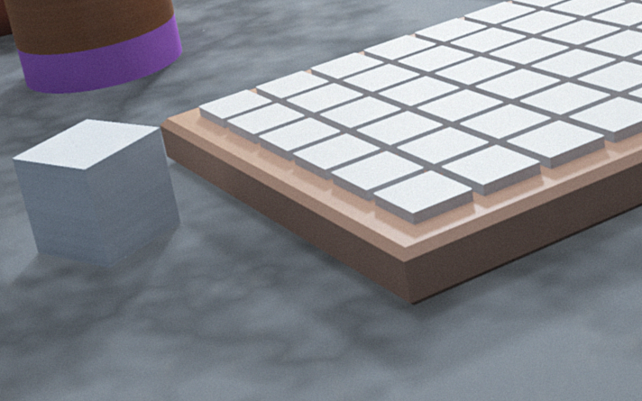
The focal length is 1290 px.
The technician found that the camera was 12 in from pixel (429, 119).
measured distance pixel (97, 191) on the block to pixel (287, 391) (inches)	3.1
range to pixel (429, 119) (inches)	12
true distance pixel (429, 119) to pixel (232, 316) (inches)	3
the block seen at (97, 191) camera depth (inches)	11.2
